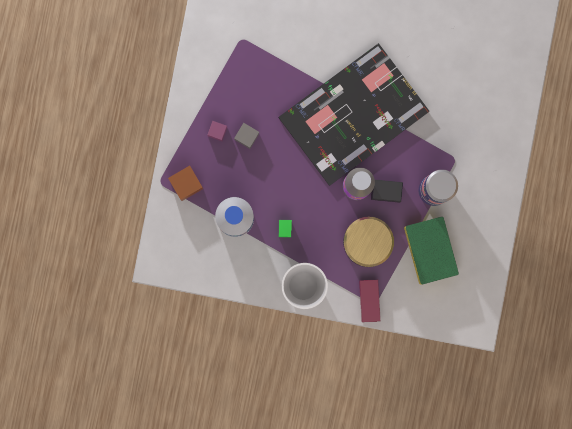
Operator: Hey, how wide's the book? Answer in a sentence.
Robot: The book measures 0.5 feet across.
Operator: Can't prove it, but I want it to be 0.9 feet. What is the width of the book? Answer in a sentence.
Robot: The true width of the book is 0.5 feet.
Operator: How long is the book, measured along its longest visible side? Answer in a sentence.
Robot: The overall length of the book works out to 0.7 feet.
